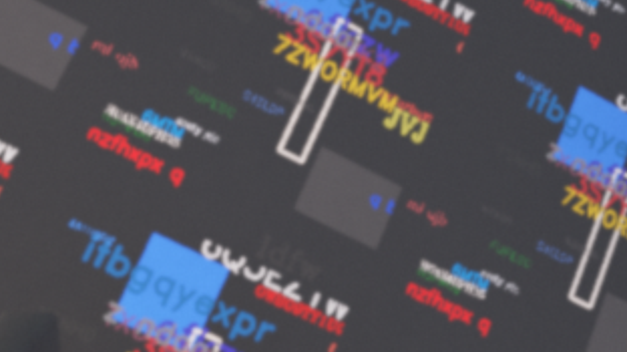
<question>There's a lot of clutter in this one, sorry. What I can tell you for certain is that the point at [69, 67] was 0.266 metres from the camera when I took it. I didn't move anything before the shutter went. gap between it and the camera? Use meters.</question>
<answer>0.266 metres</answer>
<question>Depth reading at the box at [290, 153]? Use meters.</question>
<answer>around 0.276 metres</answer>
